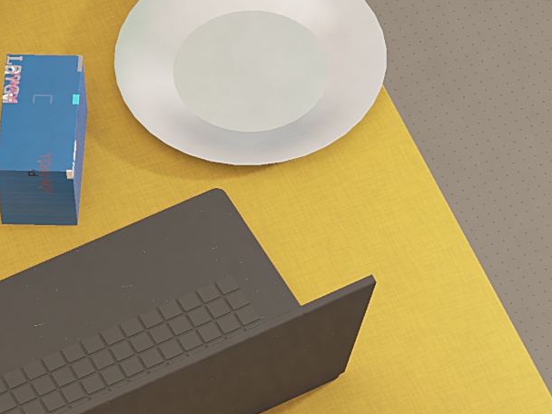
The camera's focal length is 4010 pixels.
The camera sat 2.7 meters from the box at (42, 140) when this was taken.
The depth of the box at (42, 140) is 2.7 meters.
